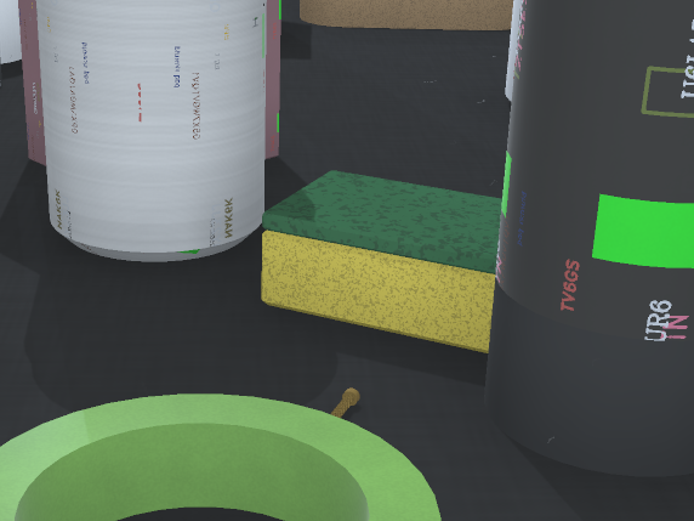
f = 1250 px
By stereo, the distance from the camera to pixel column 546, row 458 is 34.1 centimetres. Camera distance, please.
34.1 centimetres
